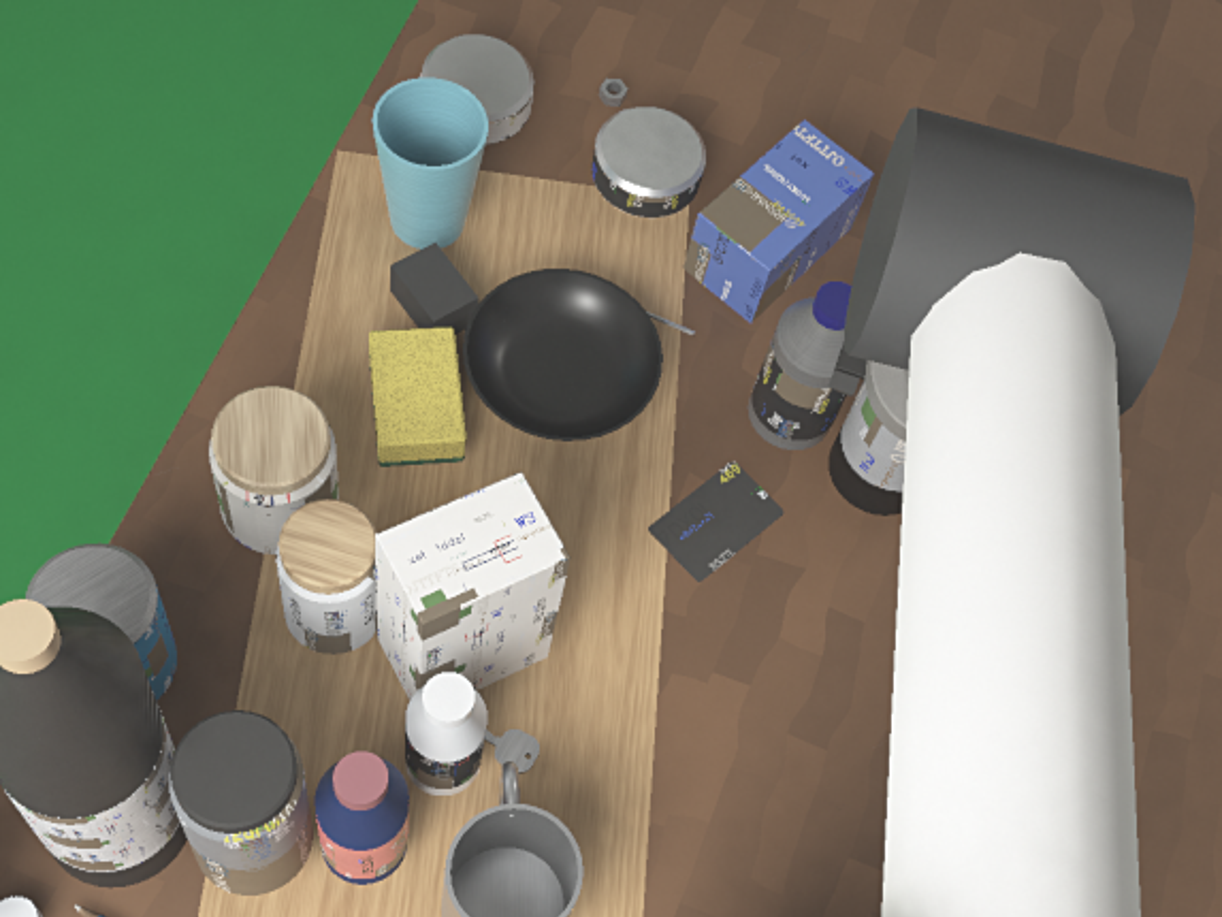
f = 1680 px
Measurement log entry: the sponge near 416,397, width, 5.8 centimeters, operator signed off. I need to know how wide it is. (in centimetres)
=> 5.8 centimeters
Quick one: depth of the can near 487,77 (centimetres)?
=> around 128 centimeters
